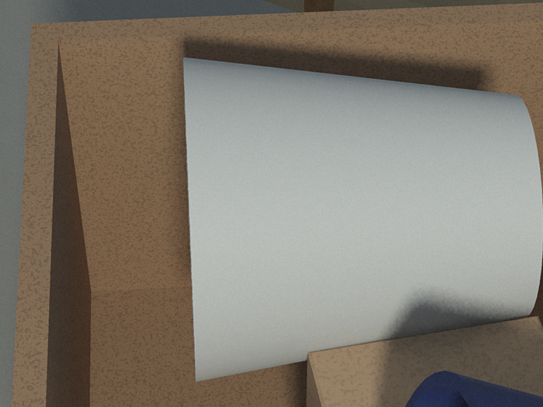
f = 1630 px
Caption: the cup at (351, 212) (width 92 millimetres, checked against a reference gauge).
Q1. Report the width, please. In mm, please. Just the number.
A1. 92

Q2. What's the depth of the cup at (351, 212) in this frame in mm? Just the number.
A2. 411

